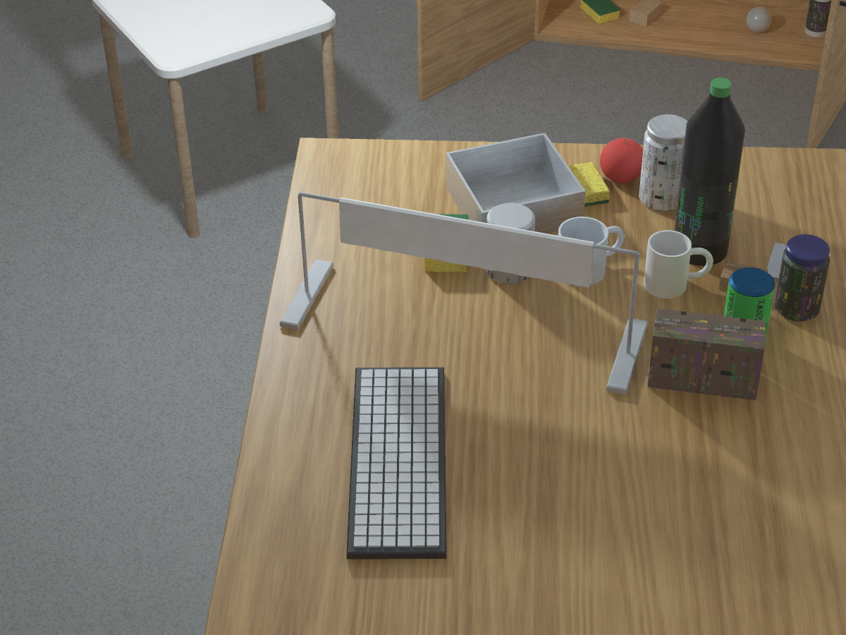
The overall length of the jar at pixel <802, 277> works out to 0.4 ft.
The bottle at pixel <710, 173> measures 0.3 ft across.
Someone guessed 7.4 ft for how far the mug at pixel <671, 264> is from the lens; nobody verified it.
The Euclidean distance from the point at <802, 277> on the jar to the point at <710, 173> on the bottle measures 0.7 ft.
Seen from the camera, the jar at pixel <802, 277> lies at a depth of 7.8 ft.
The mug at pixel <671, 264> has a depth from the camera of 8 ft.
